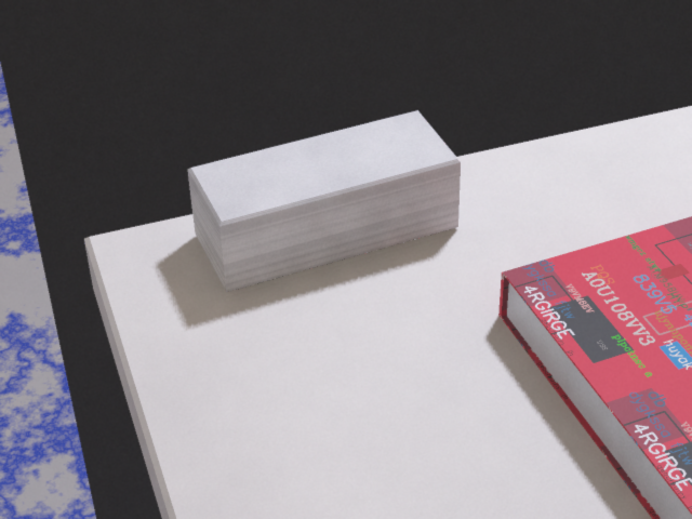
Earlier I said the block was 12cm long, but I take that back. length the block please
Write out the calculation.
Depth ≈ 53.0 cm
Edge pixels: (195, 233), (460, 166)
Apparent size = √((460 - 195)² + (233 - 166)²) = 273 px
Focal length ≈ 1390 px
Real size = depth · apparent size / focal length = 53.0 · 273 / 1390 = 10.4 cm
